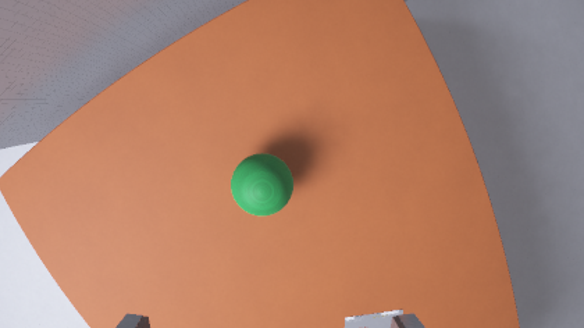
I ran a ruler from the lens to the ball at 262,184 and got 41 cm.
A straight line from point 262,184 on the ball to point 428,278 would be 35 cm long.
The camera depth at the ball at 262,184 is 41 cm.
